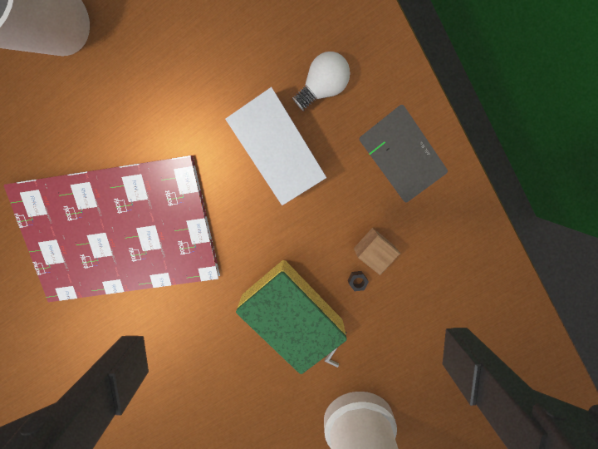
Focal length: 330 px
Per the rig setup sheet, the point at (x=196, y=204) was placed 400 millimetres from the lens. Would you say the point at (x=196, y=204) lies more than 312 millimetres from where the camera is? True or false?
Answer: True
